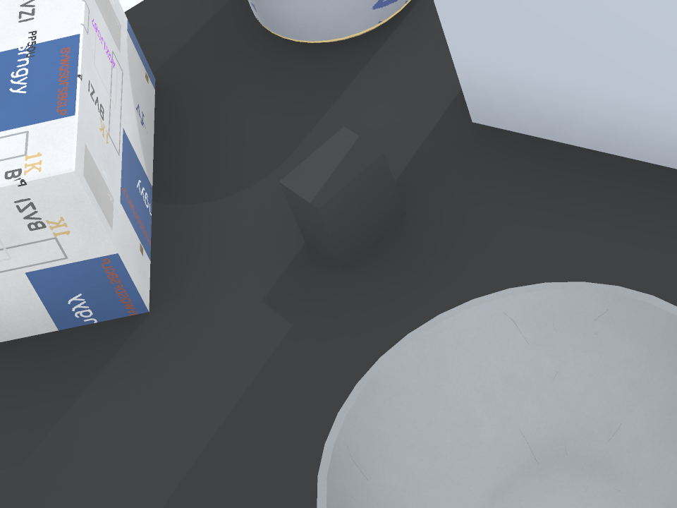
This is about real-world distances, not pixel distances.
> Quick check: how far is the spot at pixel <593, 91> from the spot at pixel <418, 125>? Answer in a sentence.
The direct distance between the spot at pixel <593, 91> and the spot at pixel <418, 125> works out to 8.3 cm.
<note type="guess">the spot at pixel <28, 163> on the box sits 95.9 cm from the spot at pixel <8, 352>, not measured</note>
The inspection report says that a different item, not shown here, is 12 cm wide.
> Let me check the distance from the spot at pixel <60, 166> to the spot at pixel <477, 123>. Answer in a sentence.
Between the spot at pixel <60, 166> and the spot at pixel <477, 123>, the distance is 16.3 cm.
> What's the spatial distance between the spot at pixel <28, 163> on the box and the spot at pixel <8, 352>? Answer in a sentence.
From the spot at pixel <28, 163> on the box to the spot at pixel <8, 352> it is 8.8 cm.
